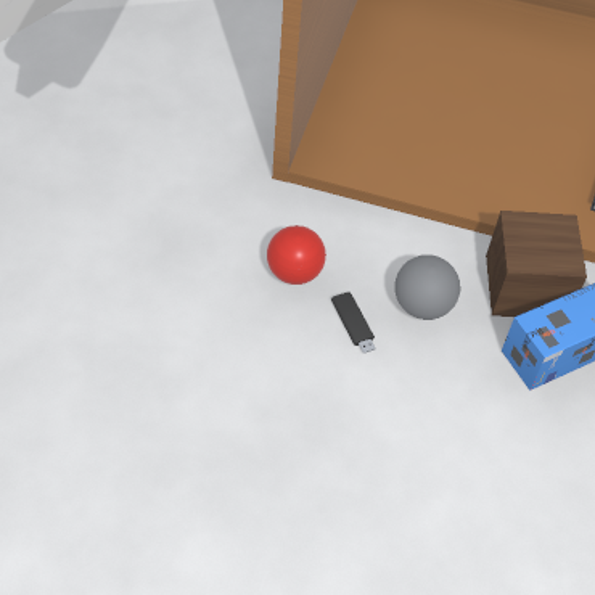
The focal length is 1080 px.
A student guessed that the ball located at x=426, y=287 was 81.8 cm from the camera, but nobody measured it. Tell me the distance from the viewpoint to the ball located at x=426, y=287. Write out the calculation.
True size ≈ 3.7 cm
Opposite edges: (404, 309), (449, 265)
Apparent size = √((449 − 404)² + (309 − 265)²) = 63 px
Depth = focal length × true size / apparent size = 1080 × 3.7 / 63 = 63.4 cm
